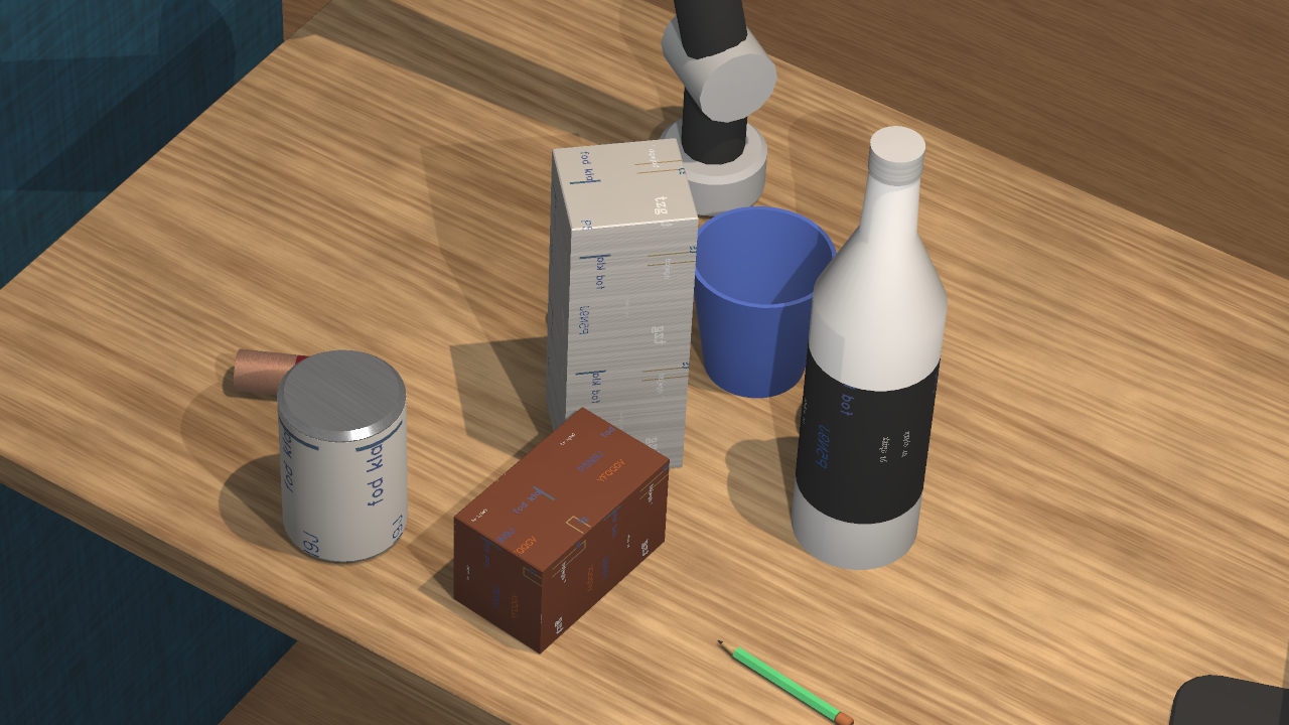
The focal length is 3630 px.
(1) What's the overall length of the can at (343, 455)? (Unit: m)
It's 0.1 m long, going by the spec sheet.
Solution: 0.1 m.
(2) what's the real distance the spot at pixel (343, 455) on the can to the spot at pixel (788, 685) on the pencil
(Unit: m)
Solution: Straight line: 0.23 m.
